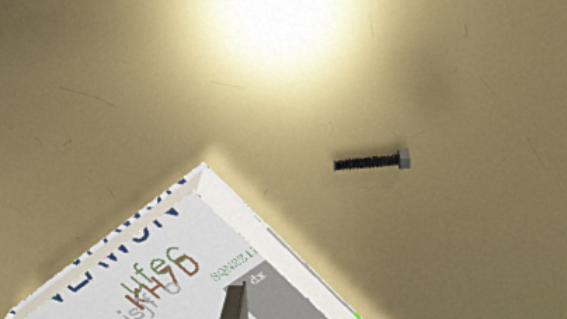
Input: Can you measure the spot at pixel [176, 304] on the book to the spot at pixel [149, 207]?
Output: 4 cm
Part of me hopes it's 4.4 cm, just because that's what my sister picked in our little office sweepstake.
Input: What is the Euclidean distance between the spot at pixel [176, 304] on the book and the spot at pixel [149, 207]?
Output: 4 cm
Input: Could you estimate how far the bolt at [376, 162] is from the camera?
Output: 20.1 cm
